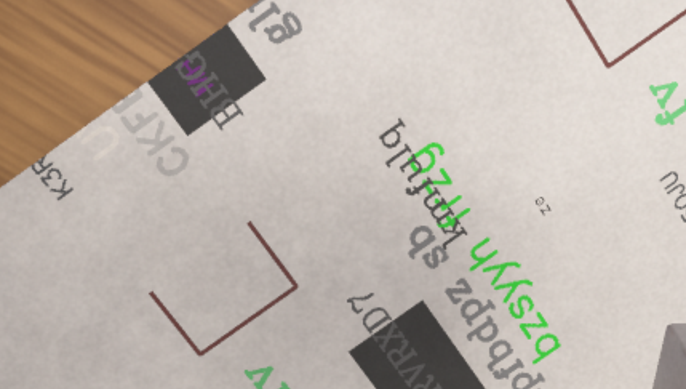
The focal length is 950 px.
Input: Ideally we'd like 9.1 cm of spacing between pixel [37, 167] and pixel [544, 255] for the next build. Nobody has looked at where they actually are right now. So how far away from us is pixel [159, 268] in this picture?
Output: ~12.5 cm
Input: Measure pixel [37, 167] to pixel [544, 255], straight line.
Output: ~7 cm
